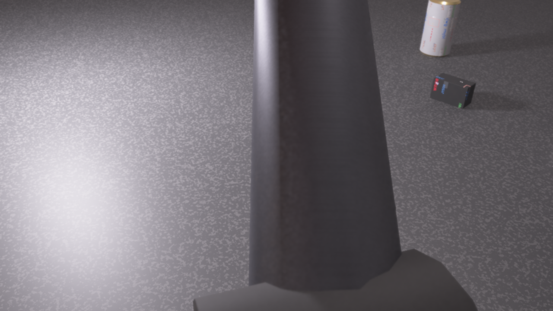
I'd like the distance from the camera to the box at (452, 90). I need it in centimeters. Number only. 86.4
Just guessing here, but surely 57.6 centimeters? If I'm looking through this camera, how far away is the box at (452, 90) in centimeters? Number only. 86.4
